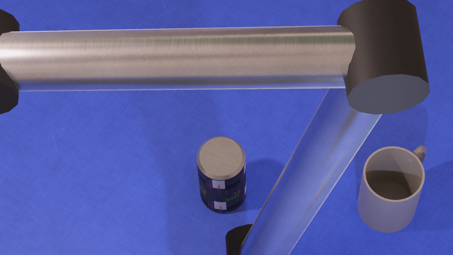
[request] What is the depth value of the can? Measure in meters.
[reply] 1.57
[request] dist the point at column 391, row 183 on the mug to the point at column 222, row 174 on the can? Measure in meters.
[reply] 0.27
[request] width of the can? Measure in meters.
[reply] 0.06
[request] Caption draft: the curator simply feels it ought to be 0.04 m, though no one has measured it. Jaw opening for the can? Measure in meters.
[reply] 0.06
